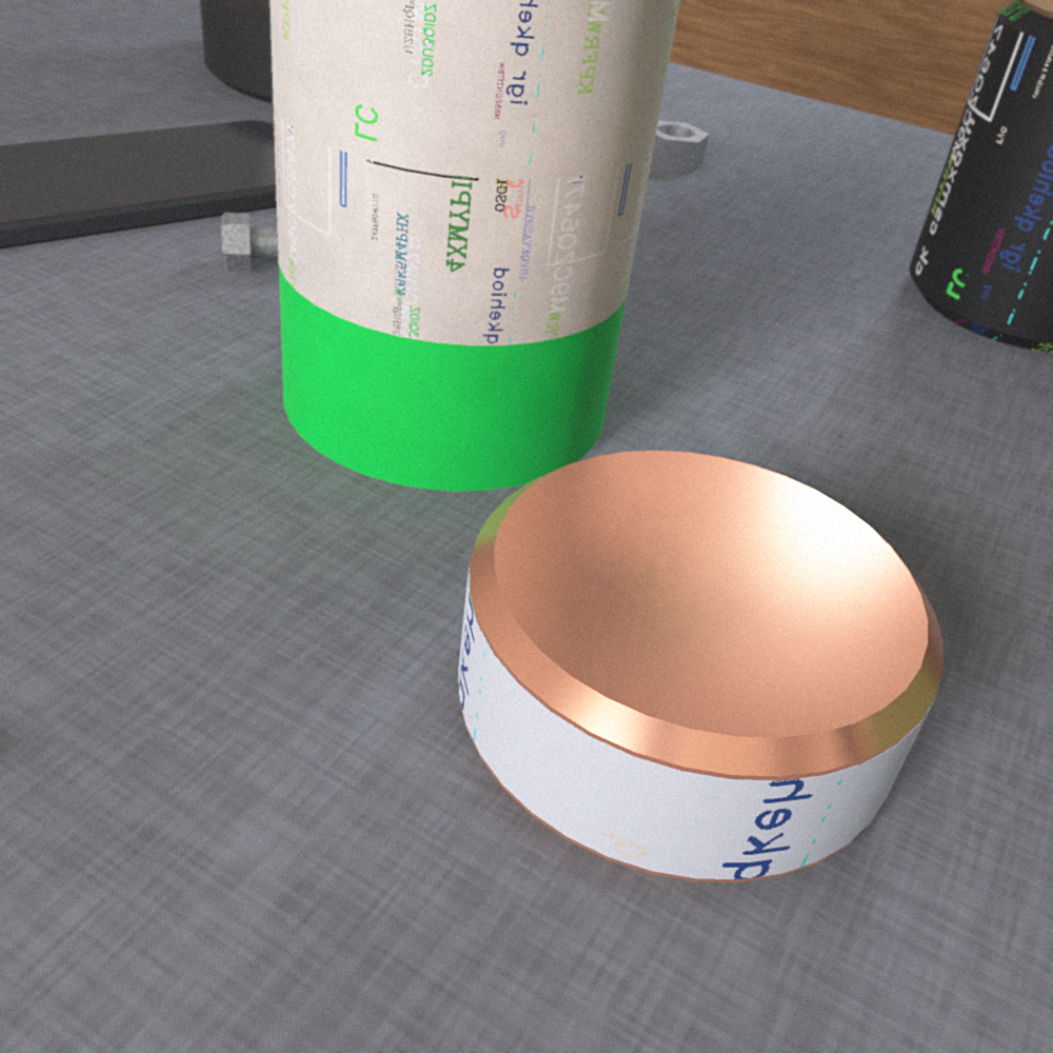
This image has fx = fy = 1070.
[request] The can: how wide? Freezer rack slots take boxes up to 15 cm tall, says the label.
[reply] Roughly 8.1 cm.
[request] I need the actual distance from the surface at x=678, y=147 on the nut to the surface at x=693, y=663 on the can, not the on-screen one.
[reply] The distance is about 34.4 cm.
